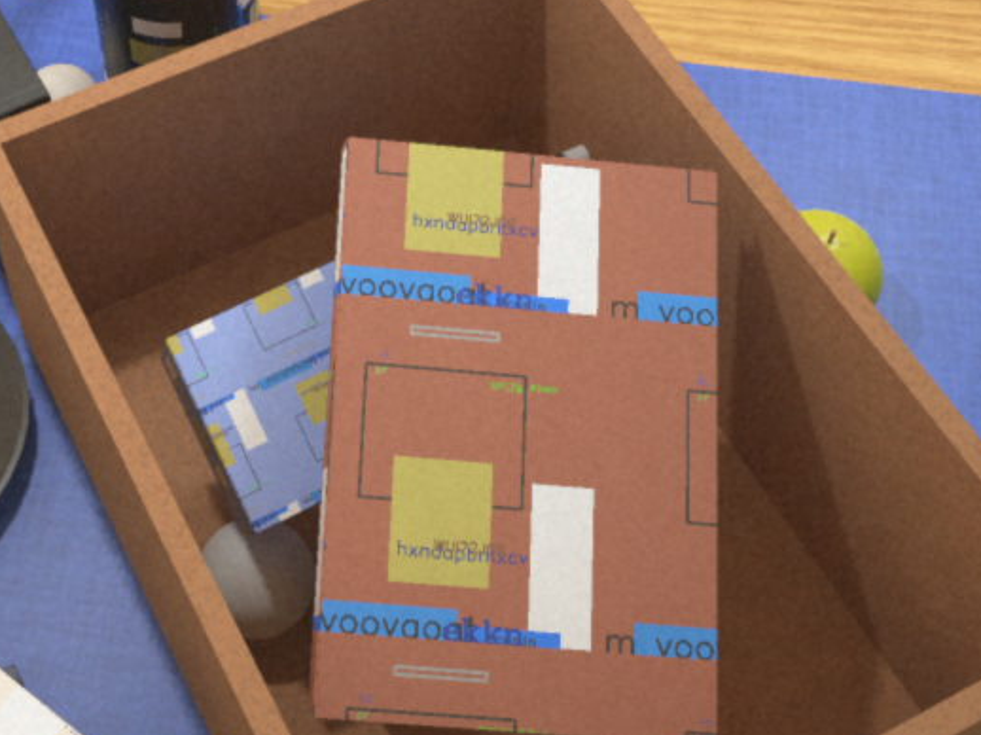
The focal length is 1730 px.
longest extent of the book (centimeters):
22.7
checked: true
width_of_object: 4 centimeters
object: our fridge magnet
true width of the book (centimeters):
15.7
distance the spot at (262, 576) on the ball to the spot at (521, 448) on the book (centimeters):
14.5
